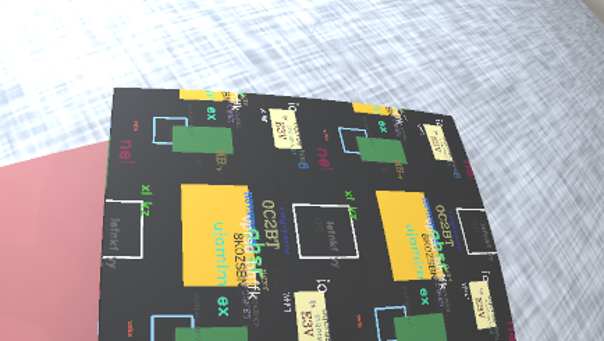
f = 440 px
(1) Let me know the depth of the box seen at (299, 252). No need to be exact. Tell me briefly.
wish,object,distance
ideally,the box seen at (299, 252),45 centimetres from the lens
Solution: Around 20 centimetres.
